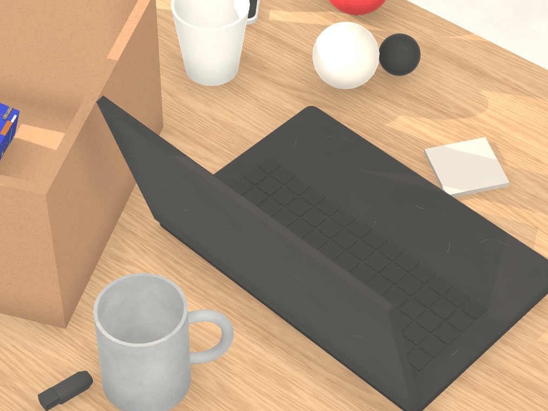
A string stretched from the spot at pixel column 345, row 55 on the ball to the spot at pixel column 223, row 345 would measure 361 millimeters.
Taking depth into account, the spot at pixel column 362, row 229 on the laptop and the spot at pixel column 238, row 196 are 246 millimeters apart.
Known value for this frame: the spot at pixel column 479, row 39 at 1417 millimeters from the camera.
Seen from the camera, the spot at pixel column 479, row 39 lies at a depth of 1417 millimeters.
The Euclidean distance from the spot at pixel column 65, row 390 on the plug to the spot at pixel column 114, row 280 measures 97 millimeters.
